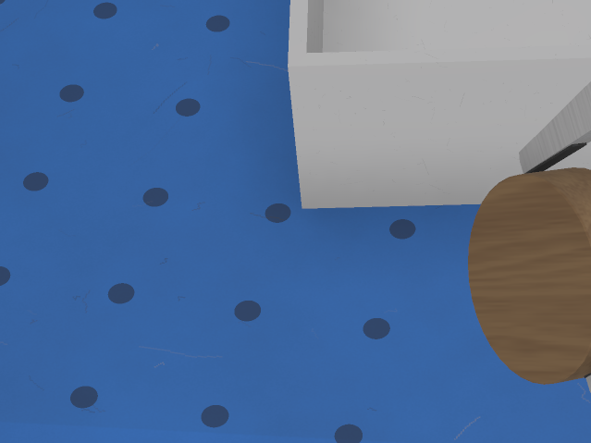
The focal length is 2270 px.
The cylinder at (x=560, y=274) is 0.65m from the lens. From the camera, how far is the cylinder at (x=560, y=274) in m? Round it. 0.65
